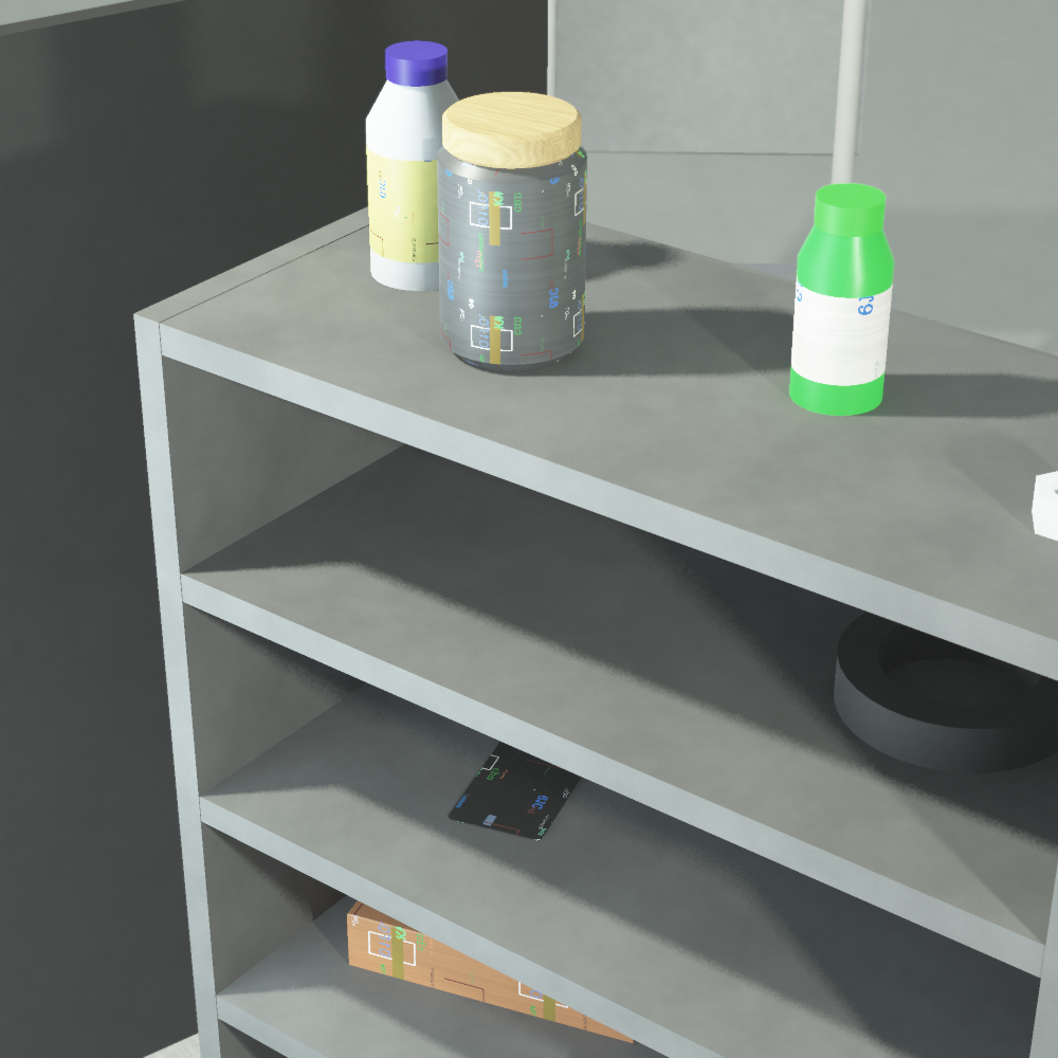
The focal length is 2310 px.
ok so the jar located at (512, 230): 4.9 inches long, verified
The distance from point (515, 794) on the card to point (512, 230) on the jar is 13.8 inches.
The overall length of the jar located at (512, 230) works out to 4.9 inches.
